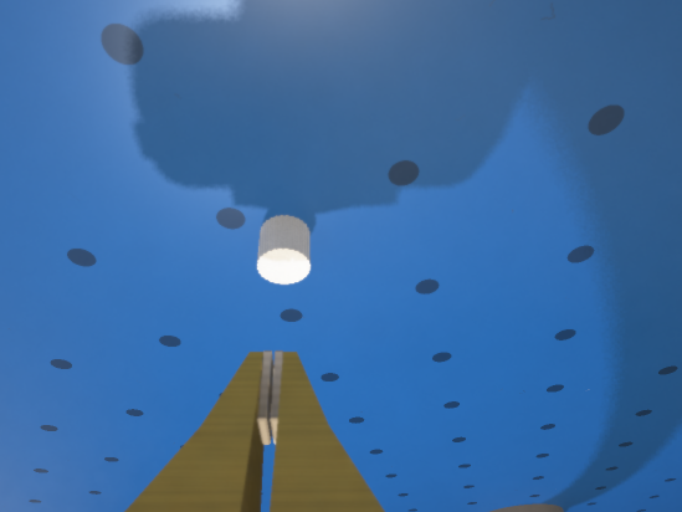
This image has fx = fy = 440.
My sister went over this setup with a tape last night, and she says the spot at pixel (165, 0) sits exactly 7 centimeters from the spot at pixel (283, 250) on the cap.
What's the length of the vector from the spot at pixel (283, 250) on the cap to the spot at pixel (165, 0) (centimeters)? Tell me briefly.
From what you told me, 7 centimeters.

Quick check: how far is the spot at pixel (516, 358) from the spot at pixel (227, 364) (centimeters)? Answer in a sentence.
I get 14 centimeters.

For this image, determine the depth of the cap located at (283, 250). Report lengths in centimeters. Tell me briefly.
14 centimeters from the camera.

